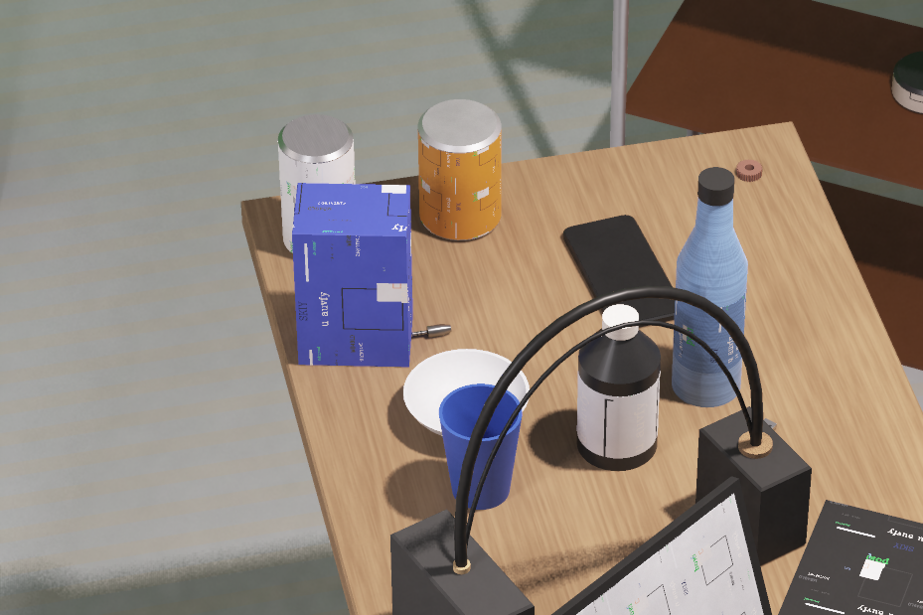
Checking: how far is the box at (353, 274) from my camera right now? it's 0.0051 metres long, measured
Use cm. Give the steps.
0.0051 metres can't be right, so I'll go by the picture.
Real size ≈ 16.3 cm
Opposite edges: (352, 184), (352, 365)
Size in pixels = 365 - 184 = 181 px
Focal length ≈ 3790 px
Depth = focal length · real size / size in pixels = 3790 · 16.3 / 181 = 341.3 cm
